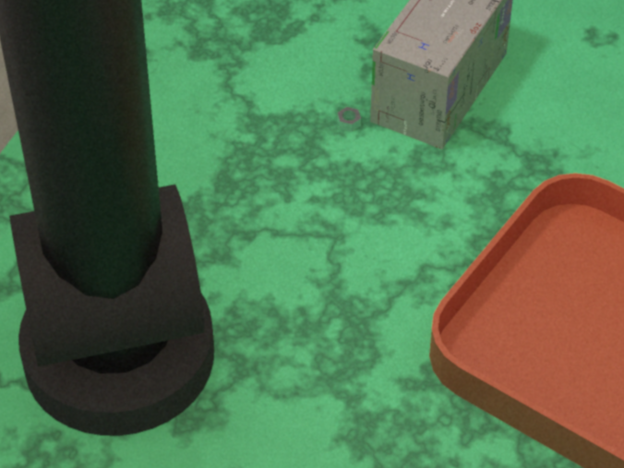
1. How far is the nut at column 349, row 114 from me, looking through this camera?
The camera is 123.9 centimeters from the nut at column 349, row 114.
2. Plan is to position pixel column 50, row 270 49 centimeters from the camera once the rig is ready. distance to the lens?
Roughly 98.1 centimeters.
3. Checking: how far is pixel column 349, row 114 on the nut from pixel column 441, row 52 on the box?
Around 9.8 centimeters.
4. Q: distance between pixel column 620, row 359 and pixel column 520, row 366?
I'd say 6.7 centimeters.
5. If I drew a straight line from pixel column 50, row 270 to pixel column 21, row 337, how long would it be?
That's roughly 10.6 centimeters.
